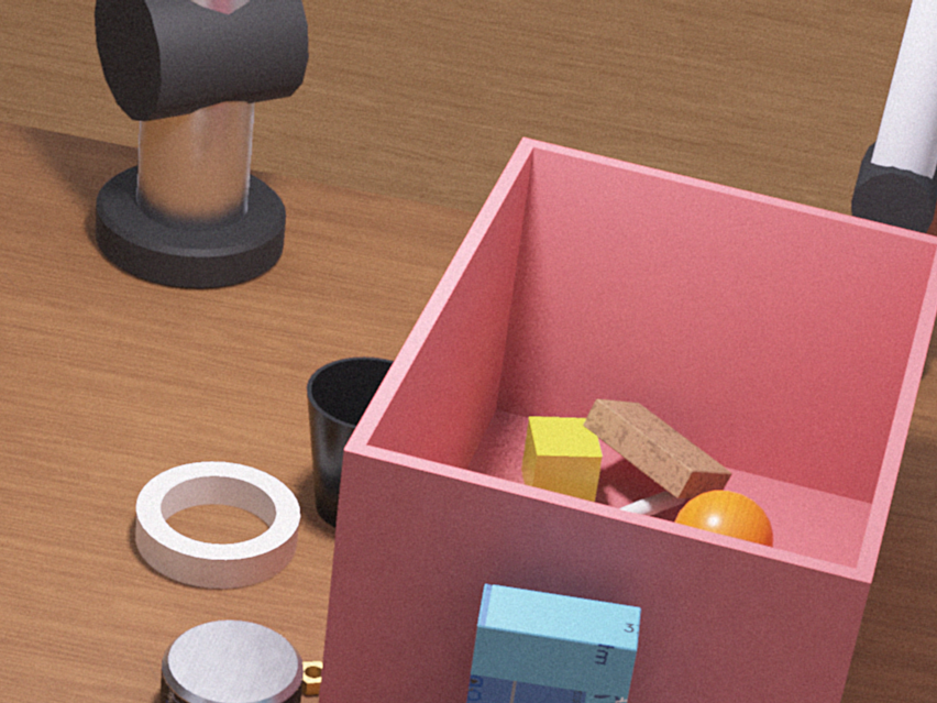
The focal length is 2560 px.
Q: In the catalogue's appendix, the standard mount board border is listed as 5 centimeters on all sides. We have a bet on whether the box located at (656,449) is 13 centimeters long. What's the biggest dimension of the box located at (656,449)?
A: Roughly 10 centimeters.
